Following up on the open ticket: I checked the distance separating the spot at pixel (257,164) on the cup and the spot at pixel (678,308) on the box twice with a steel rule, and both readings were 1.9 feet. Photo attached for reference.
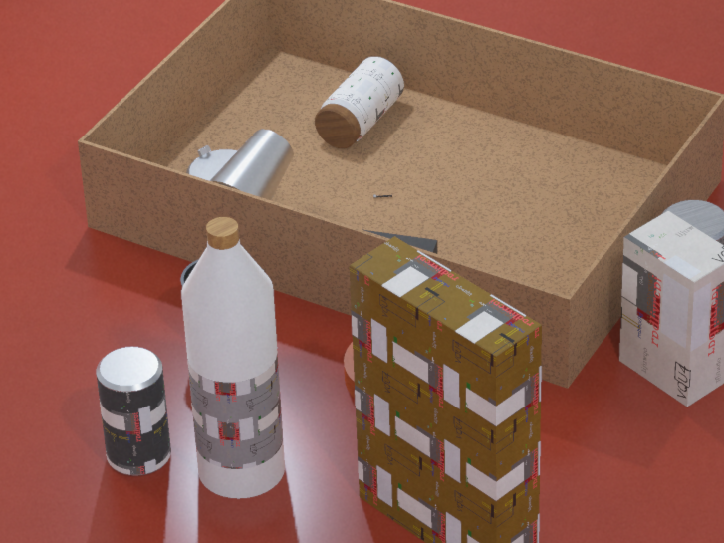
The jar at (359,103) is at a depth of 11.3 feet.
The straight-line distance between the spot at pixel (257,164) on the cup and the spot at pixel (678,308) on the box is 1.9 feet.
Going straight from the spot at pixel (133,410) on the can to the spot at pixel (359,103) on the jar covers 2.2 feet.
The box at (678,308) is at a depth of 9.9 feet.
